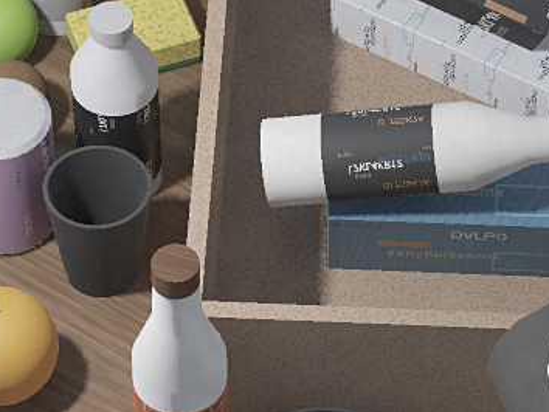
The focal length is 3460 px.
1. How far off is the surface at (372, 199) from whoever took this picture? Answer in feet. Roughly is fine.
8 ft
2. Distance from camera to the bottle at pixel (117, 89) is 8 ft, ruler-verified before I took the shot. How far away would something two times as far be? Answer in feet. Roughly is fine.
16 ft
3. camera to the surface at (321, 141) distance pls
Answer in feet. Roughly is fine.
8 ft
